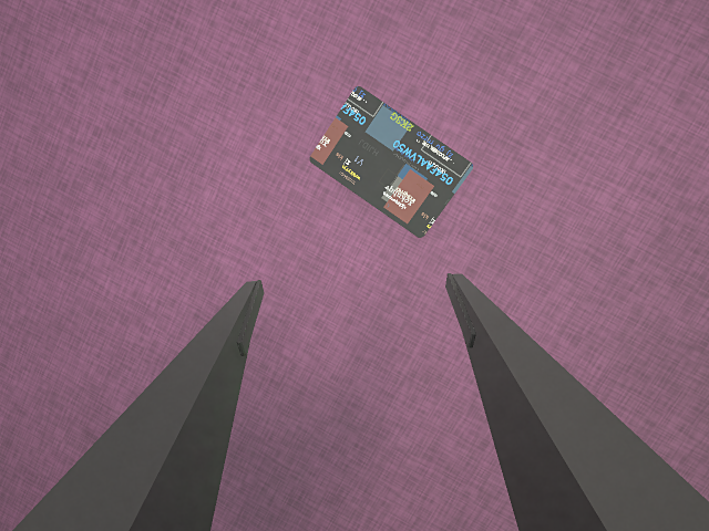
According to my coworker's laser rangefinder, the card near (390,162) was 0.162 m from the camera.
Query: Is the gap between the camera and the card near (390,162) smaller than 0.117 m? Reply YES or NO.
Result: NO
